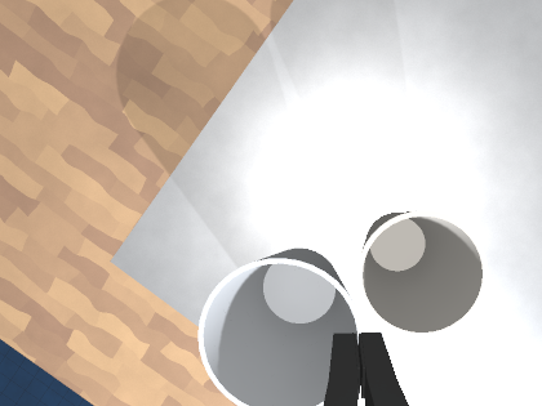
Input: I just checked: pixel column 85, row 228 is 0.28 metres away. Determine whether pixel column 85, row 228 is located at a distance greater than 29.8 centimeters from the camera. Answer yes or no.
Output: no
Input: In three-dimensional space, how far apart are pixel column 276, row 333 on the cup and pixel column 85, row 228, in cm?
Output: 13.1 centimeters
